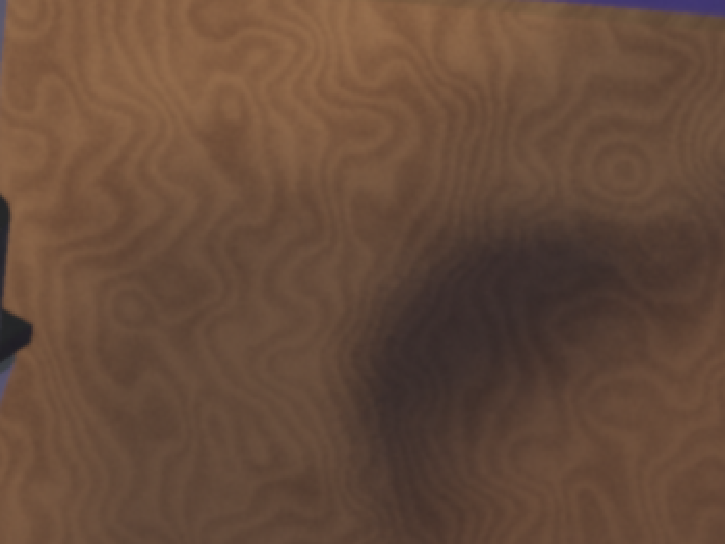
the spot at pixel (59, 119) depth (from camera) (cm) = 140
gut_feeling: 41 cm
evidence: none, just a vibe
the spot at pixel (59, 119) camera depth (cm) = 140
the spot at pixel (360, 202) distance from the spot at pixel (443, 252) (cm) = 4
